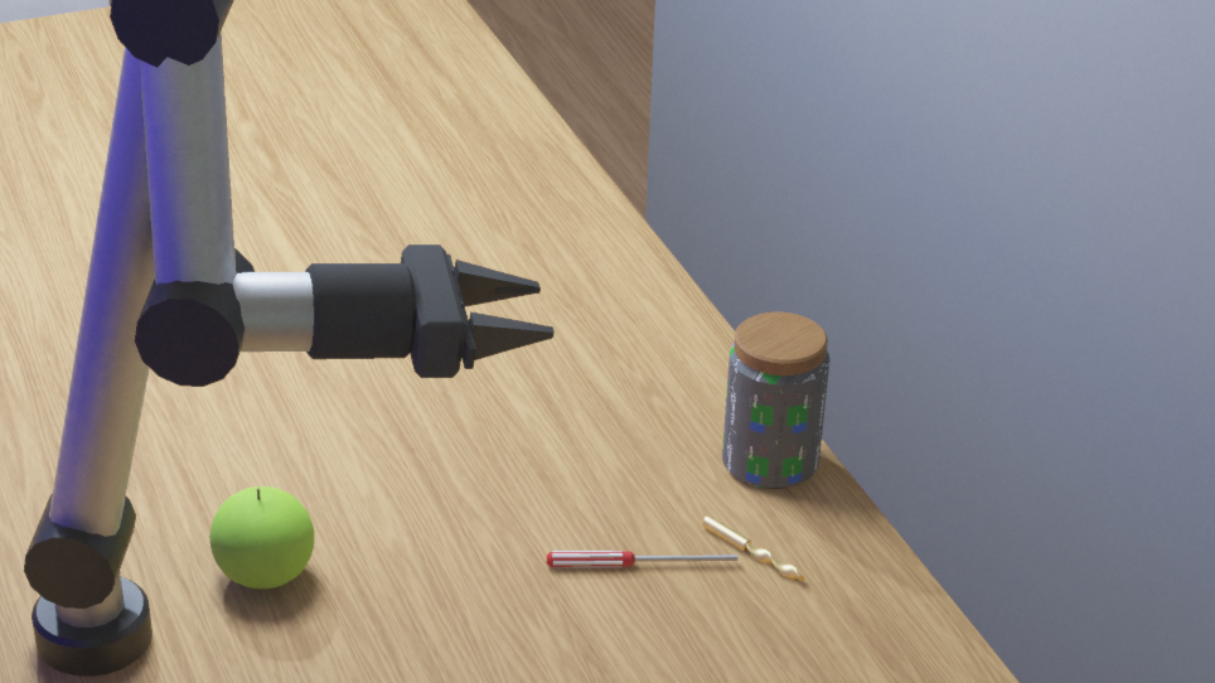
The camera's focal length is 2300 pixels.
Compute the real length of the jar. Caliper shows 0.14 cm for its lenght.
I think there's been a mix-up: it looks like 0.14 meters, not 0.14 cm.
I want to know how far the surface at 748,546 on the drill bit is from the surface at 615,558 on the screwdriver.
roughly 0.11 meters
